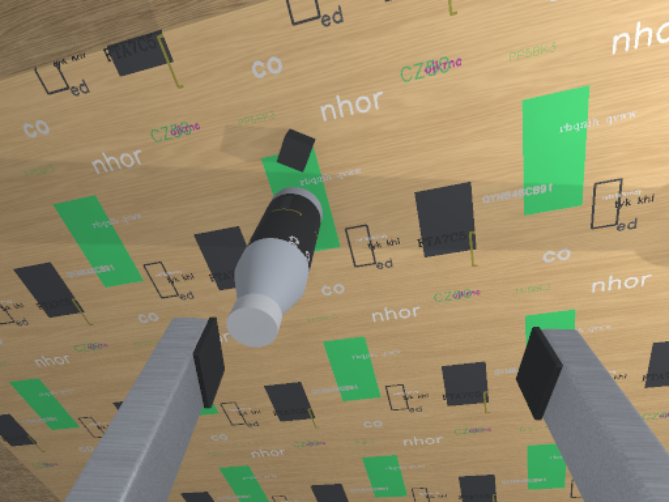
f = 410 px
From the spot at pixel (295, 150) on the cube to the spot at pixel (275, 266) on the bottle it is 10.7cm.
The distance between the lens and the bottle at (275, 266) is 25.5cm.
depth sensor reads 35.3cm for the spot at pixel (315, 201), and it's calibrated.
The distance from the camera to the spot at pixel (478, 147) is 32.7cm.
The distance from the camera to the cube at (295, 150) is 31.7cm.
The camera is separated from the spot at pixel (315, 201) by 35.3cm.
